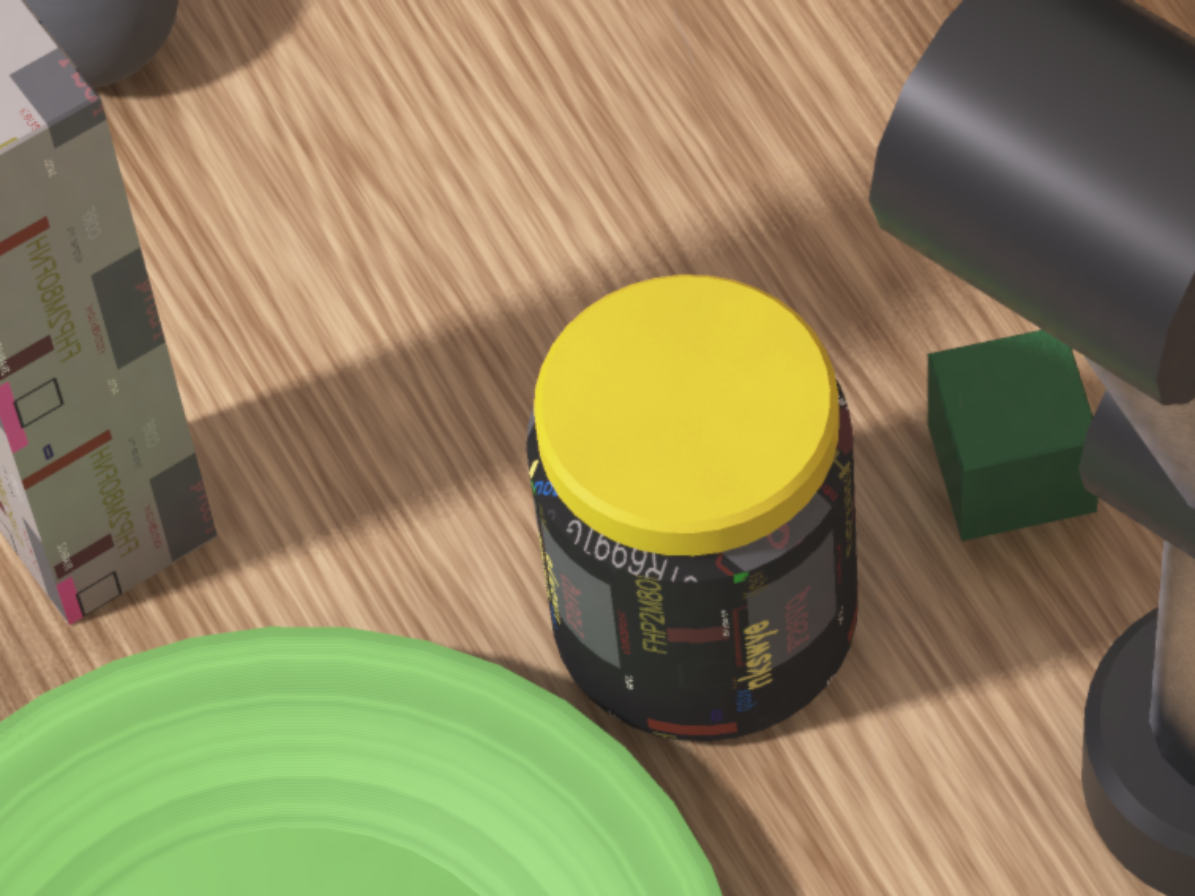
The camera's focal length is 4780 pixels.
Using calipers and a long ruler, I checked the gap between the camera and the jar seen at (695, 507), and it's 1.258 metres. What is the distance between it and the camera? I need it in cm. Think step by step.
Depth ≈ 125.8 cm (from the question)
So the depth is 125.8 cm.
